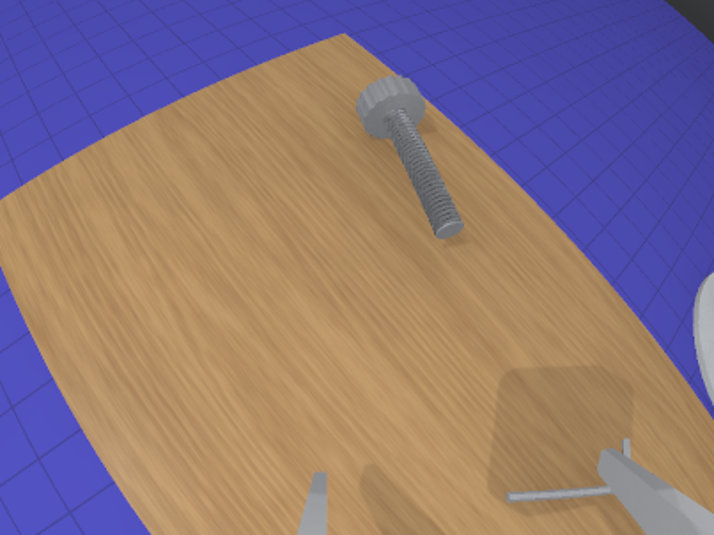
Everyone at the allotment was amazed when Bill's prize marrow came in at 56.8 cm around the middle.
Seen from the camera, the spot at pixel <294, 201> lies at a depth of 18.6 cm.
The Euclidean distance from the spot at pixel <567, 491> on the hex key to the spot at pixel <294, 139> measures 17.8 cm.
